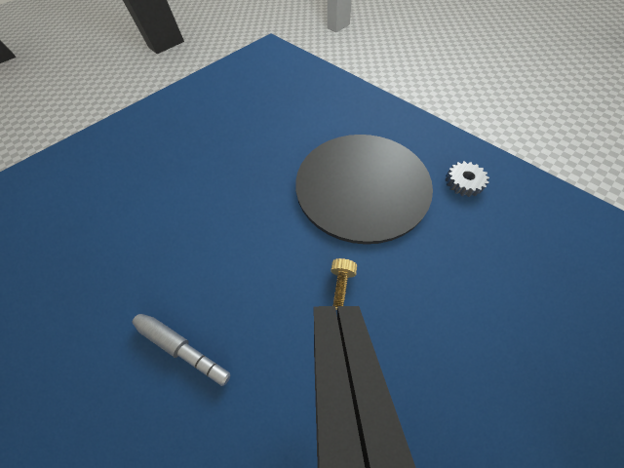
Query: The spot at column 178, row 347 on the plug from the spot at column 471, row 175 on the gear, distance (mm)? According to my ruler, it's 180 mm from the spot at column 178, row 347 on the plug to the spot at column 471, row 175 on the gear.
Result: 180
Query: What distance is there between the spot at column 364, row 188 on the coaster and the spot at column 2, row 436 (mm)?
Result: 198
